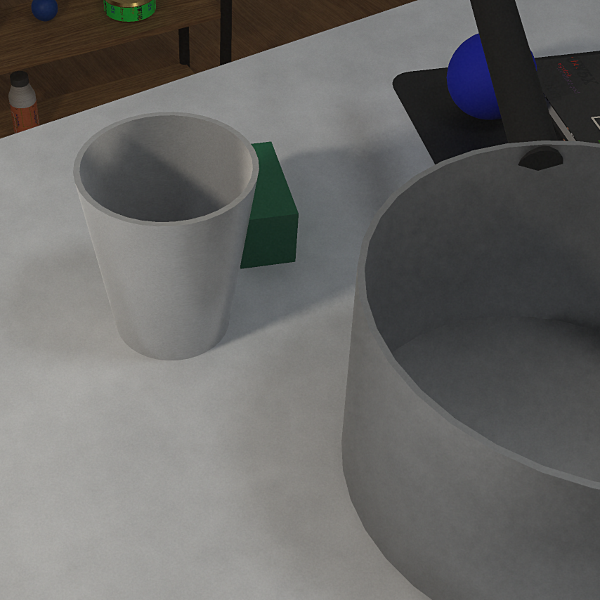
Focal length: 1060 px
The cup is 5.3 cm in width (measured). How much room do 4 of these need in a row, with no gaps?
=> It works out to 21.2 cm.
